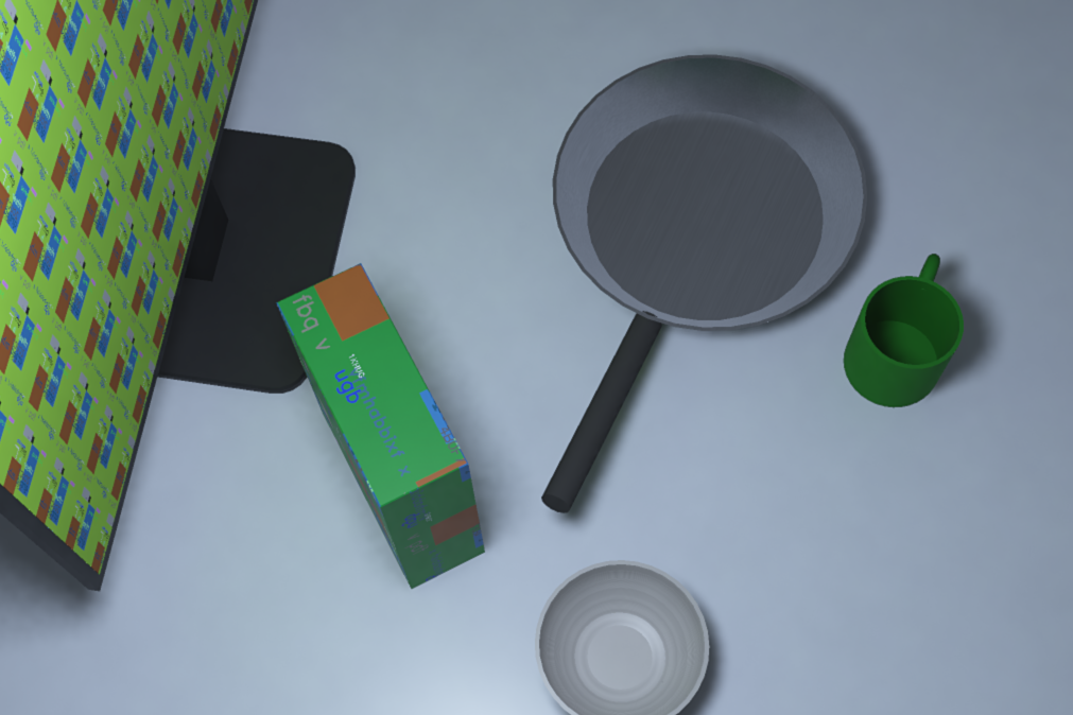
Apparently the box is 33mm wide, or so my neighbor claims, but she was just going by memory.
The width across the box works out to 65mm.
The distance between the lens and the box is 963mm.
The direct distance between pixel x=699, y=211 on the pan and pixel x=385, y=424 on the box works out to 387mm.
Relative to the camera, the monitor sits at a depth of 927mm.
